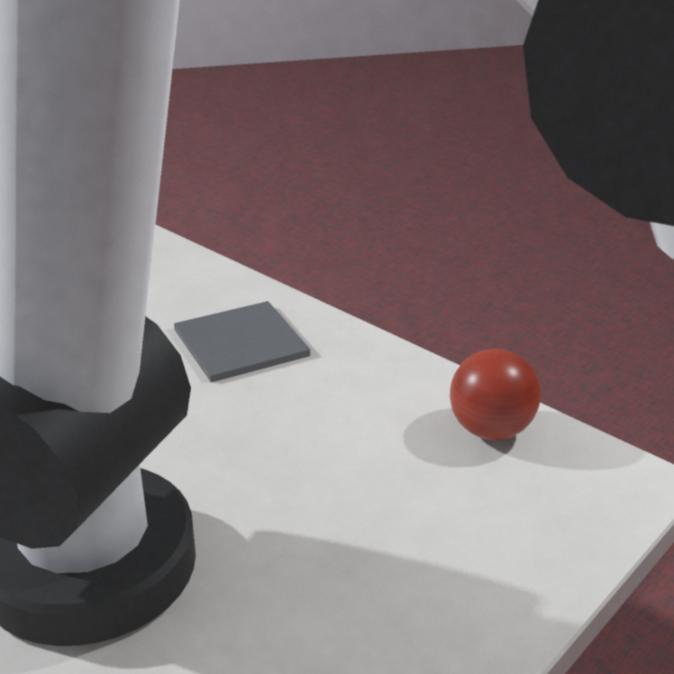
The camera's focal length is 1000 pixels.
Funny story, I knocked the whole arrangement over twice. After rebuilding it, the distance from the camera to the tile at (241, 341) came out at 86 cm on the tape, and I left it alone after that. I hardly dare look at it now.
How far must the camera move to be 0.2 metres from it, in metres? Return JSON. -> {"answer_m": 0.66}
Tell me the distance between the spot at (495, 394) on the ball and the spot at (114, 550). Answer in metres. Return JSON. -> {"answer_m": 0.286}
